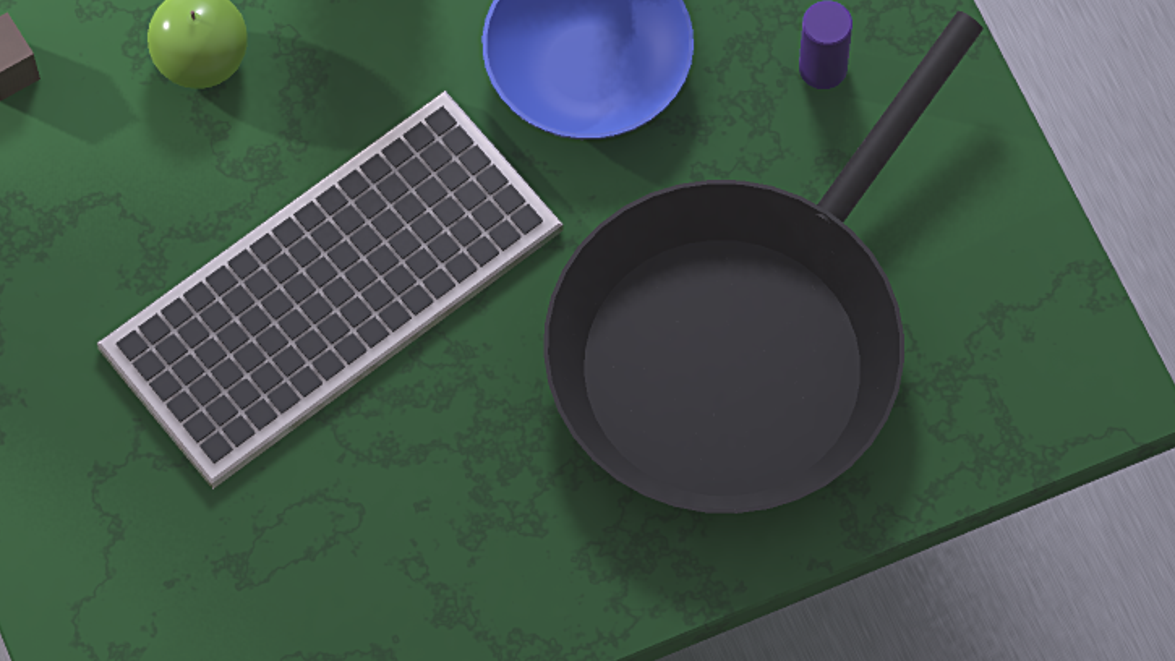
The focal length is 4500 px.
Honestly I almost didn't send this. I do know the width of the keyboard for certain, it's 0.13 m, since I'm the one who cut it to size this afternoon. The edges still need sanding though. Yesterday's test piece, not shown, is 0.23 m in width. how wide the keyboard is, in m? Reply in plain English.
0.13 m wide.

